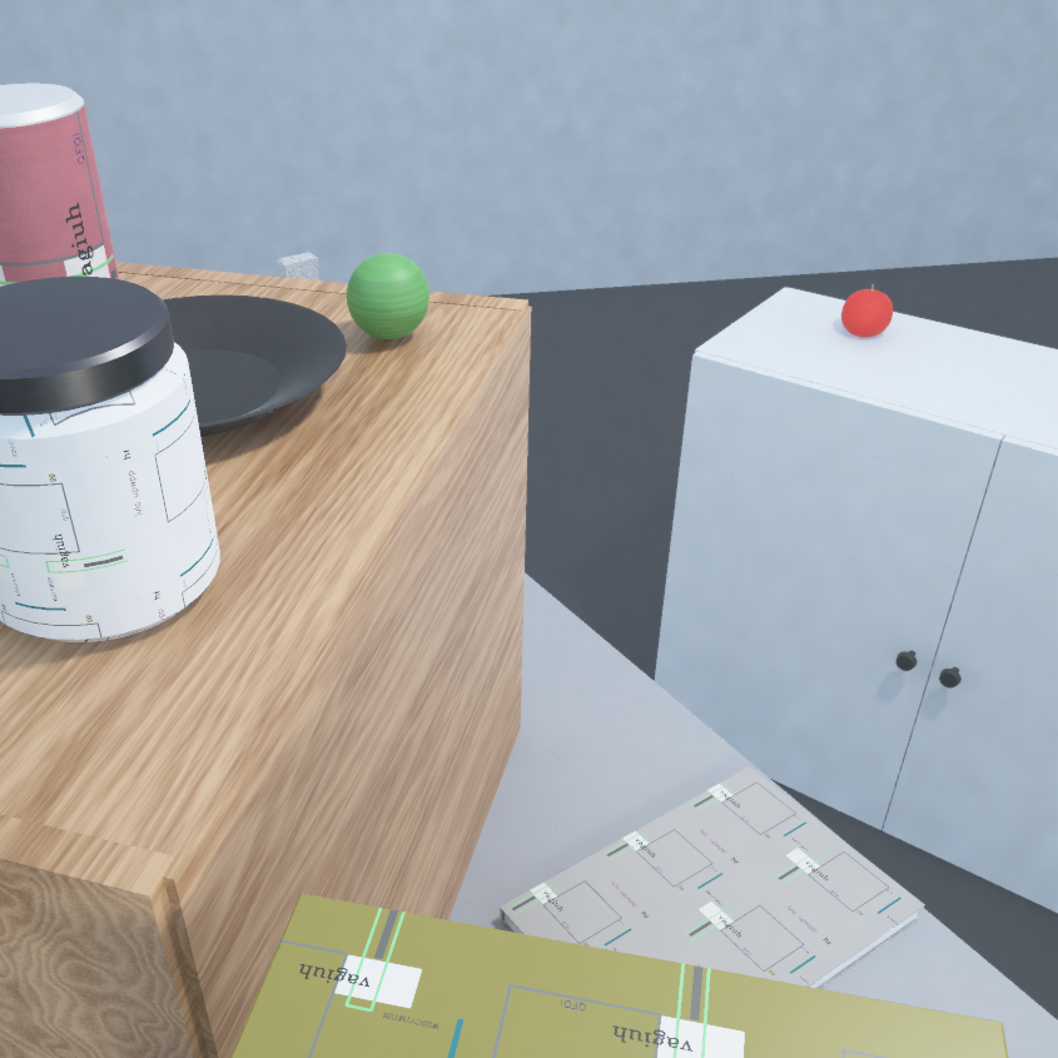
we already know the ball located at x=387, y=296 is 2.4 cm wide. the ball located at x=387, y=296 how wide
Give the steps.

Physical span = 2.4 cm (your figure)
There's nothing to calculate: the width is 2.4 cm.
